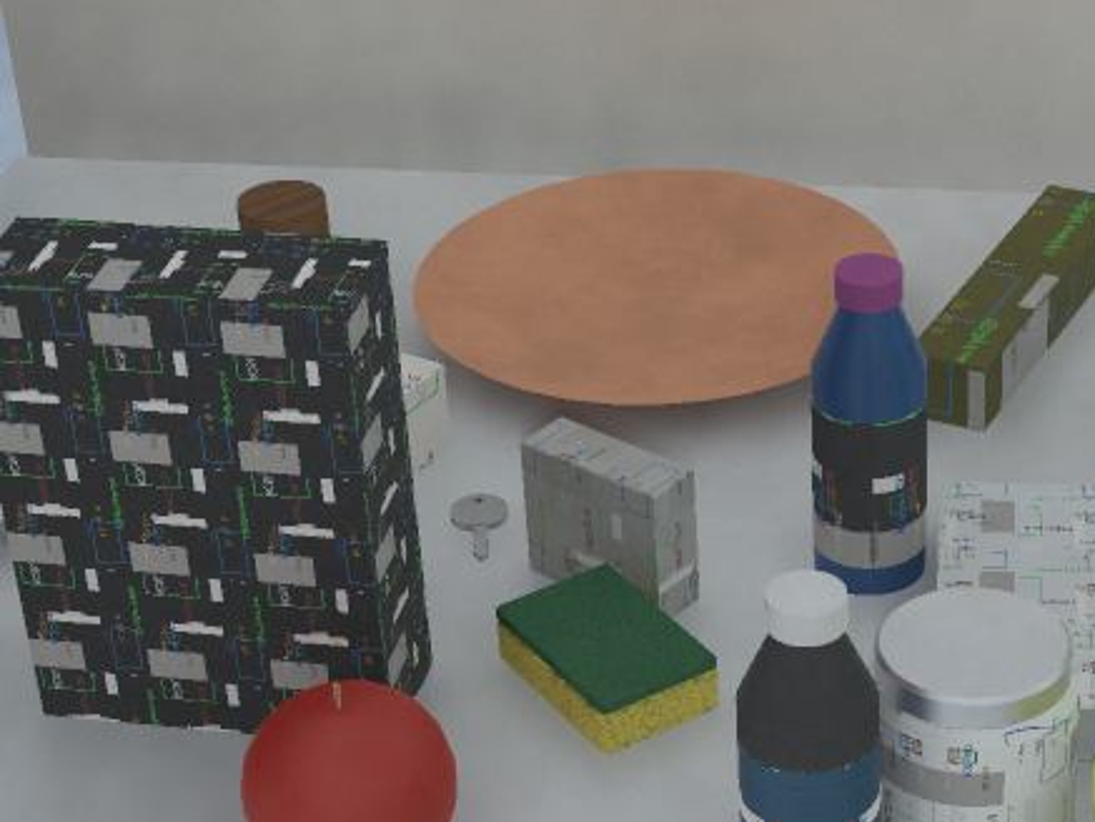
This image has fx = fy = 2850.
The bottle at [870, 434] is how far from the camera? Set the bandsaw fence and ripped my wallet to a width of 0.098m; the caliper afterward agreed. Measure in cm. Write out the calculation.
True size ≈ 5.0 cm
Endpoints: (813, 424), (925, 424)
Apparent size = 925 - 813 = 112 px
Distance from the camera = focal length × true size / apparent size = 2850 × 5.0 / 112 = 127.2 cm
